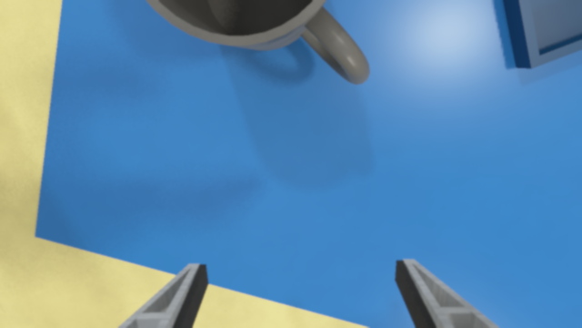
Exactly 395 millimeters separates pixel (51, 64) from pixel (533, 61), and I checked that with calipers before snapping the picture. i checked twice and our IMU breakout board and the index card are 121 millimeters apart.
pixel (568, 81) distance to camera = 297 millimeters
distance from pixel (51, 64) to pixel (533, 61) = 395 millimeters
